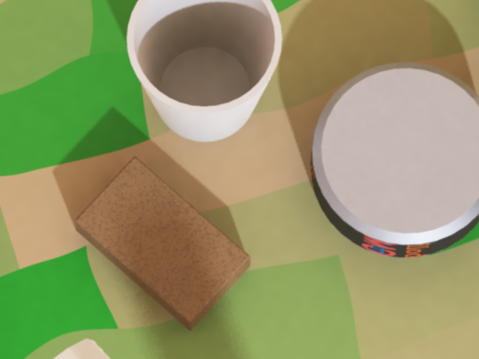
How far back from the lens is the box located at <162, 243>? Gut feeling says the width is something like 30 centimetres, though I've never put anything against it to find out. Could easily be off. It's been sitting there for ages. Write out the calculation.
Actual size ≈ 4.3 cm
Opposite edges: (130, 278), (193, 207)
Apparent size = √((193 − 130)² + (278 − 207)²) = 95 px
Focal length ≈ 3190 px
Depth = focal length × actual size / apparent size = 3190 × 4.3 / 95 = 144.4 cm
